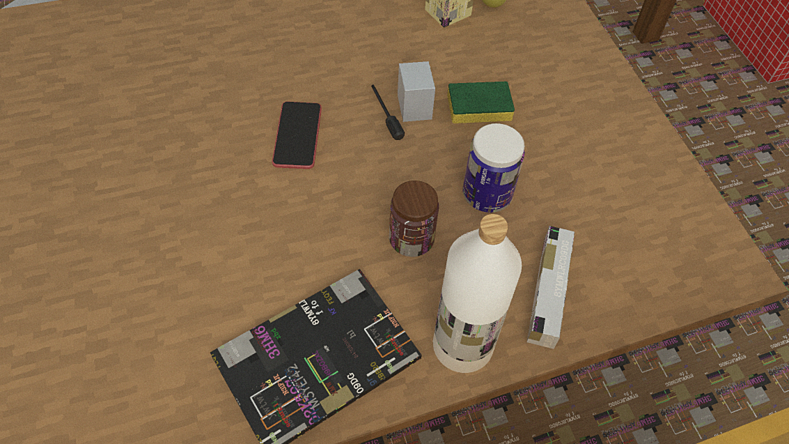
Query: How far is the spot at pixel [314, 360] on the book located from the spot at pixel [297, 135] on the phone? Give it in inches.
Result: About 16 inches
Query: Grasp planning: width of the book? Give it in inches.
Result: About 6.5 inches
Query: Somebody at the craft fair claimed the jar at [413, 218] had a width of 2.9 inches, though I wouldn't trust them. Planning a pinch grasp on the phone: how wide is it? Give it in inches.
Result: About 2.7 inches
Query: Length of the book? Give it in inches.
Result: About 9.4 inches
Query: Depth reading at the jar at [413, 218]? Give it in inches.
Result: About 40.1 inches
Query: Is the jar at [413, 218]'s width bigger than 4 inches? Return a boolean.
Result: False
